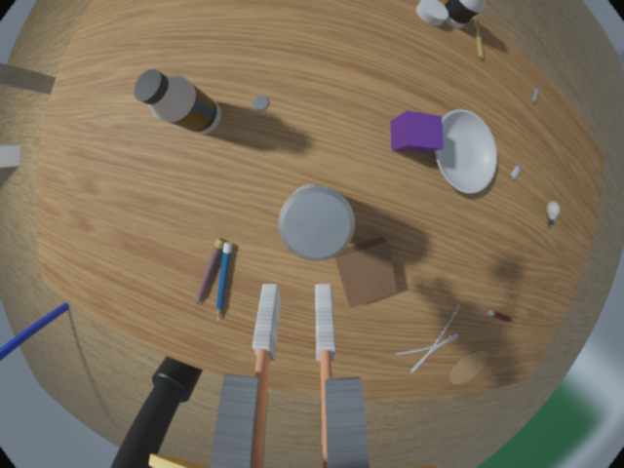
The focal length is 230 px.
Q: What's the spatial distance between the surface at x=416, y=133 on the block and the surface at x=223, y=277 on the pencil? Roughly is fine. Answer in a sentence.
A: I'd say 29 cm.
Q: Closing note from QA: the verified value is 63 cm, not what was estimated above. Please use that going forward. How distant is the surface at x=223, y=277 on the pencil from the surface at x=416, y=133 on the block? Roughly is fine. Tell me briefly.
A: 63 cm
